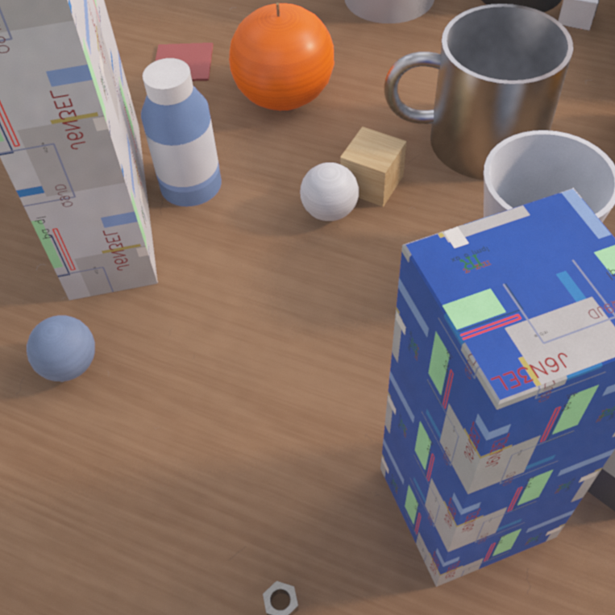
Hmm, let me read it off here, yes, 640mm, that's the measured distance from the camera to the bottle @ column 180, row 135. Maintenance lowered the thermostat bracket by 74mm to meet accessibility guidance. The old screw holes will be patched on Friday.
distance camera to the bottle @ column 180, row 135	640mm.
